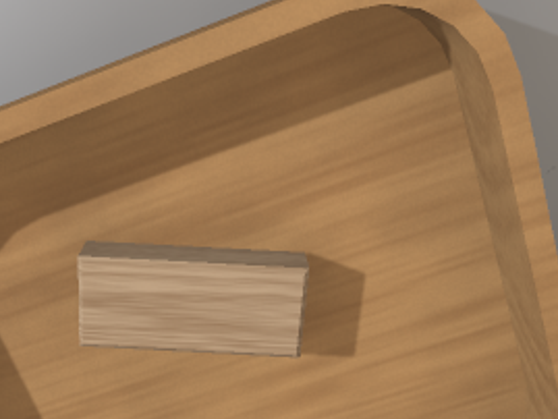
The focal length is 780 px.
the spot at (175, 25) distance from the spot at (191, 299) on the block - 7 centimetres
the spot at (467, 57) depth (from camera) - 19 centimetres
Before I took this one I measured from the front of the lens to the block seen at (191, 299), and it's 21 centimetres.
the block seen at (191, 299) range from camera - 21 centimetres
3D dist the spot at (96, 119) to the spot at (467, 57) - 10 centimetres
